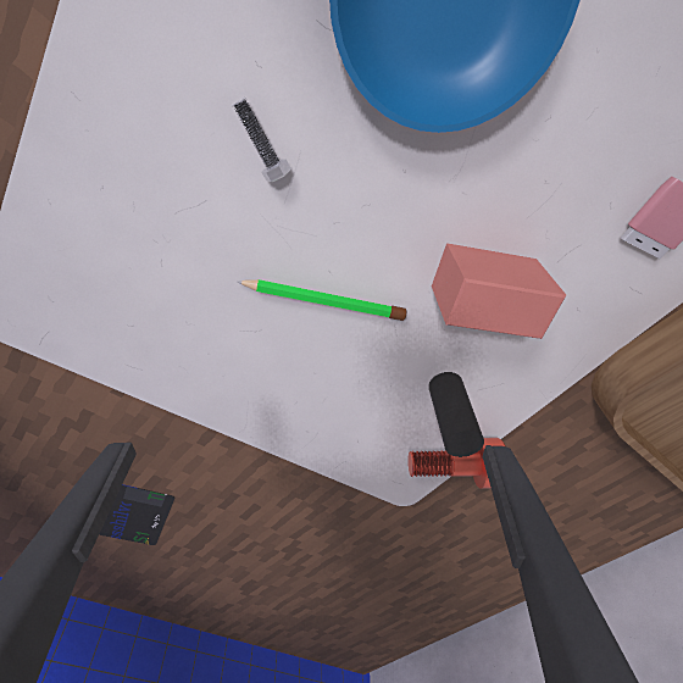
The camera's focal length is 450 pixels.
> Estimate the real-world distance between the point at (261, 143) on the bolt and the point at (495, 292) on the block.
13.6 cm
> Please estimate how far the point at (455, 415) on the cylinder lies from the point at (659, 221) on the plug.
15.7 cm
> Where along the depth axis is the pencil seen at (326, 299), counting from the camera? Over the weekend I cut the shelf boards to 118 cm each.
27.2 cm
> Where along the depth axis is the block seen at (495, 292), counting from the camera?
23.1 cm
